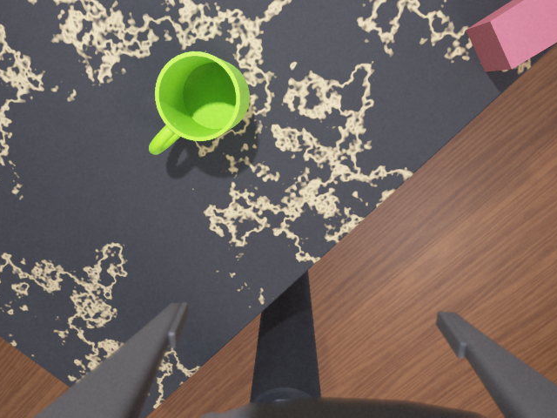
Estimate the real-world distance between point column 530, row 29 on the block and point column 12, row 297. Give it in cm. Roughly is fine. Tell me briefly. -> Roughly 58 cm.
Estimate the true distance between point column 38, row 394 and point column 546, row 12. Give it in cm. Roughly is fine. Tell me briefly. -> Roughly 161 cm.
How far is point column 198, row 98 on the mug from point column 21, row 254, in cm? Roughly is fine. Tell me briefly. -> I'd say 27 cm.
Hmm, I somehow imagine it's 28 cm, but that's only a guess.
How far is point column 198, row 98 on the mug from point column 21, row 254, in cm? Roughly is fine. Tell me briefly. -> Just about 27 cm.
